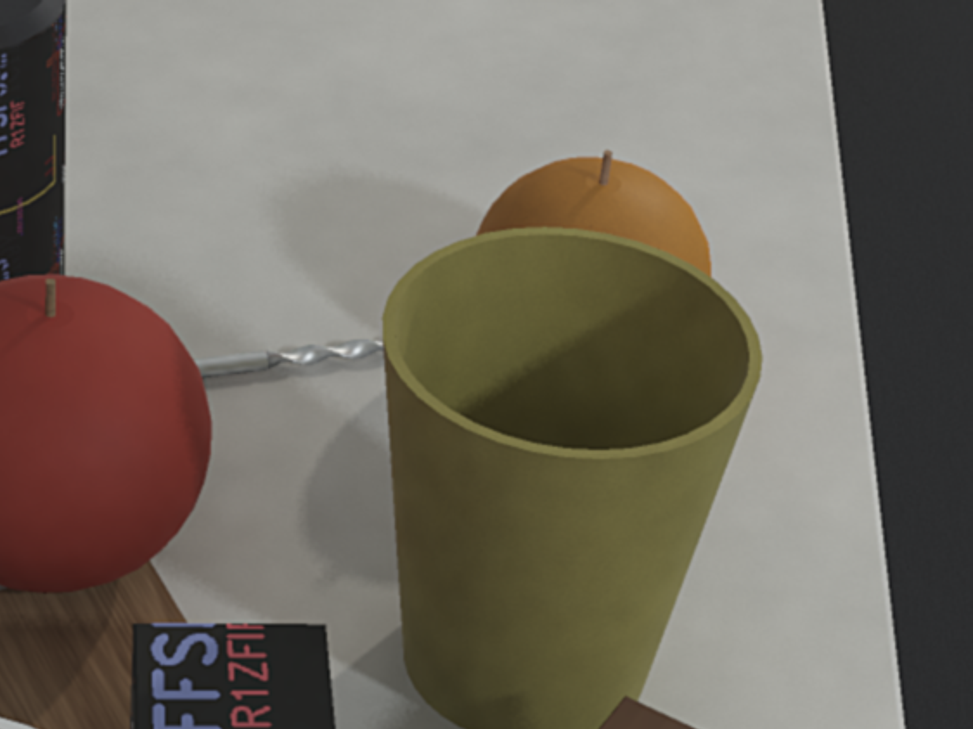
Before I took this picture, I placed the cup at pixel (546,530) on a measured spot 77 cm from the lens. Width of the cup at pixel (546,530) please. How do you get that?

Distance = 77.0 cm (given)
Edges: (388, 424), (698, 540)
Size in the image = √((698 − 388)² + (540 − 424)²) = 331 px
Focal length ≈ 2850 px
Physical size = distance × size in the image ÷ focal length = 77.0 × 331 ÷ 2850 = 8.9 cm
